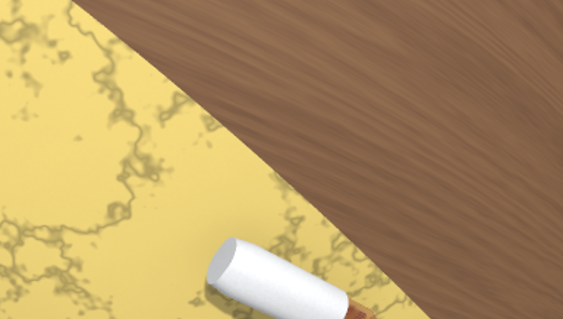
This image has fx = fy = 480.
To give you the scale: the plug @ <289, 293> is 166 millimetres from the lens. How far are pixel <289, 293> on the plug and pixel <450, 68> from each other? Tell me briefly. A string stretched from pixel <289, 293> on the plug to pixel <450, 68> would measure 101 millimetres.
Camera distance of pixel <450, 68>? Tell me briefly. Along the camera's viewing axis, pixel <450, 68> is 172 millimetres out.
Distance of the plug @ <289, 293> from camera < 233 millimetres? Yes.
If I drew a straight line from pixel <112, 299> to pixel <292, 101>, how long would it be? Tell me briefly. The segment joining pixel <112, 299> and pixel <292, 101> has a length of 99 millimetres.
